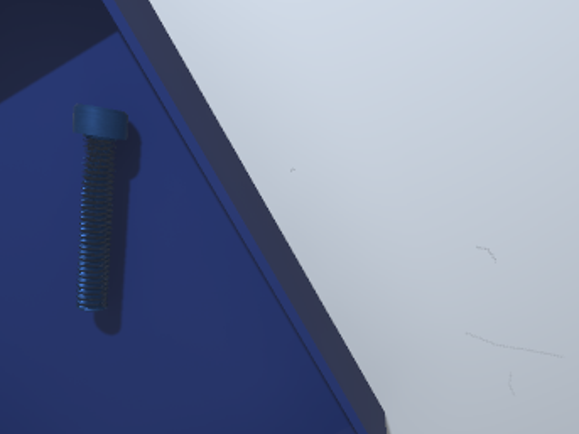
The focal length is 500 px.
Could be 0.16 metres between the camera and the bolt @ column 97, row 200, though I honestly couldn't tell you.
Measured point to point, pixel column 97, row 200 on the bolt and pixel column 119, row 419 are 0.084 metres apart.
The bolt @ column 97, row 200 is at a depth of 0.174 metres.
